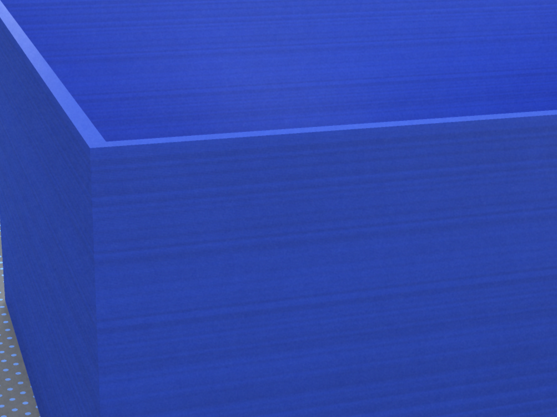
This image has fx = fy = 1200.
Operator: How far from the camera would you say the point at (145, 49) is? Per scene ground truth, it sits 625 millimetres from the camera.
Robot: 625 millimetres
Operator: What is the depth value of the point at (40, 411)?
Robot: around 520 millimetres
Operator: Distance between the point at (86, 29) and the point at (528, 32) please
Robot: around 255 millimetres
